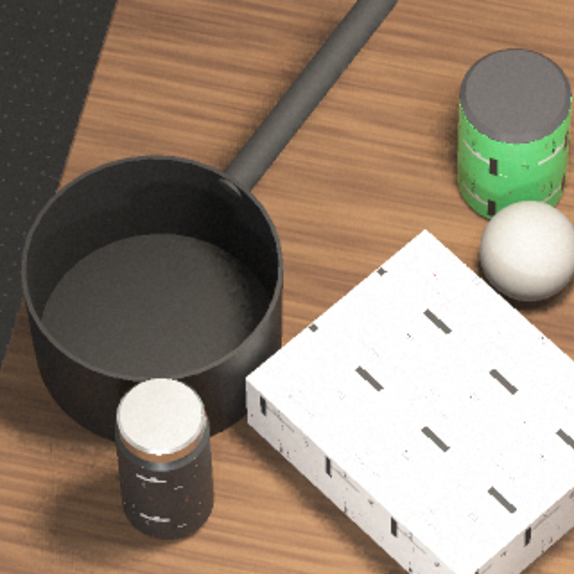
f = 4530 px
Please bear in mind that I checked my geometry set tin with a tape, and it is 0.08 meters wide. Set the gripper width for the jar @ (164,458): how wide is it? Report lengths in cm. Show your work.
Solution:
Distance from the camera ≈ 286.7 cm
Edges: (119, 461), (210, 454)
Apparent span = √((210 − 119)² + (461 − 454)²) = 91 px
Real span = distance from the camera × apparent span ÷ focal length = 286.7 × 91 ÷ 4530 = 5.8 cm
